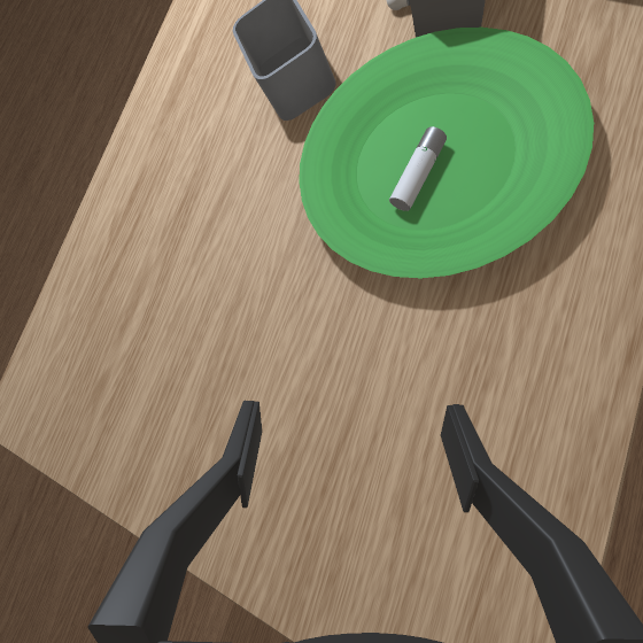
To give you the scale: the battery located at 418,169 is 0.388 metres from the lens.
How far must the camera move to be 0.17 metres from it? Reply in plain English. That would be 0.218 metres.
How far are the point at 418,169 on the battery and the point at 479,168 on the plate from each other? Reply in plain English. It comes to 0.059 metres.
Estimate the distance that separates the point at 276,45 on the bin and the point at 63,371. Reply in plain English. It comes to 0.501 metres.
